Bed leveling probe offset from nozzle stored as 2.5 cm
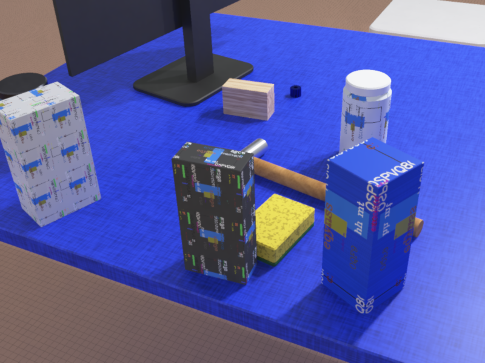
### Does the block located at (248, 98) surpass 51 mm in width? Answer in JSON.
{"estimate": true}

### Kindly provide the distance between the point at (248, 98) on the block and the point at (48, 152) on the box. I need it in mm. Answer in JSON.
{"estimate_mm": 397}

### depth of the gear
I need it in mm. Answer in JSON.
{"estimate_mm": 1150}

